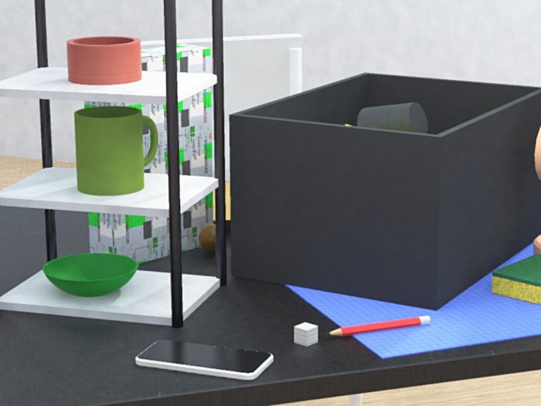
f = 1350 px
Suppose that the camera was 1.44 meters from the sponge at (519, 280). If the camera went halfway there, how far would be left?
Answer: Going by the figure you gave, it's 0.72 meters.
